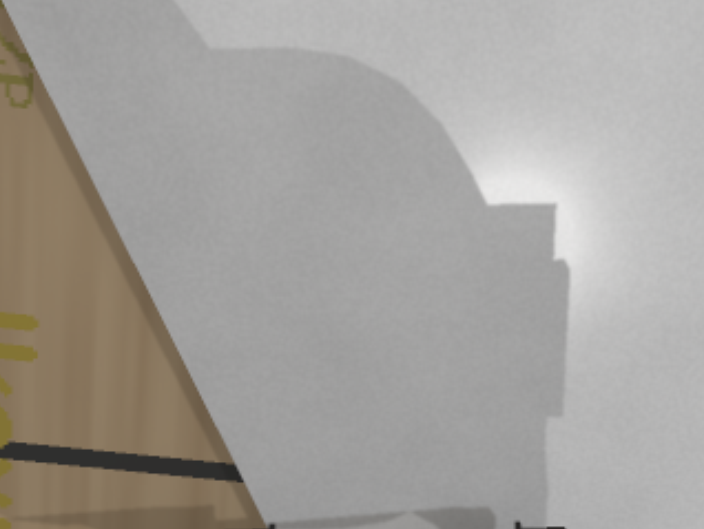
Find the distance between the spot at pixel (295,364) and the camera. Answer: The camera is 148mm from the spot at pixel (295,364).
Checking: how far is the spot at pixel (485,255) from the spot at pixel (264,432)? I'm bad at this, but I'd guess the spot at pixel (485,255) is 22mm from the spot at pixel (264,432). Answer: About 41mm.
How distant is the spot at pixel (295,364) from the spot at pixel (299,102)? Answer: The distance is about 37mm.
